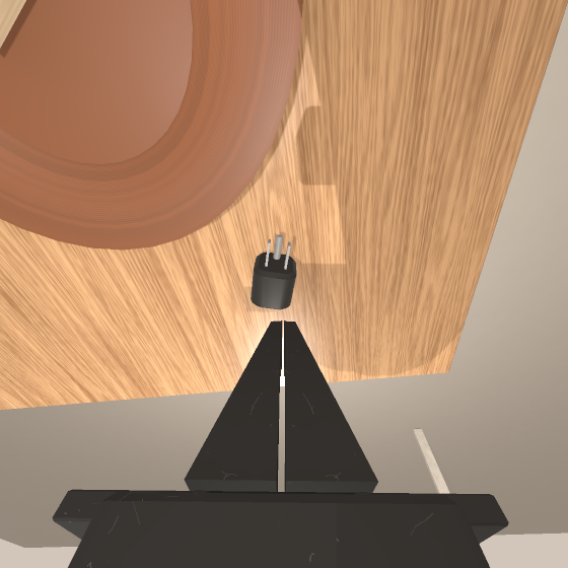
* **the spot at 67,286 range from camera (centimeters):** 20.3
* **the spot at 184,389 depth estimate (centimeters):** 27.6
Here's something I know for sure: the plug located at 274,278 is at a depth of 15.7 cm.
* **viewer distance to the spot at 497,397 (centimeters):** 152.5
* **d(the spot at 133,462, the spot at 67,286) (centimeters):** 260.8
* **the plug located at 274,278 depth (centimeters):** 15.7
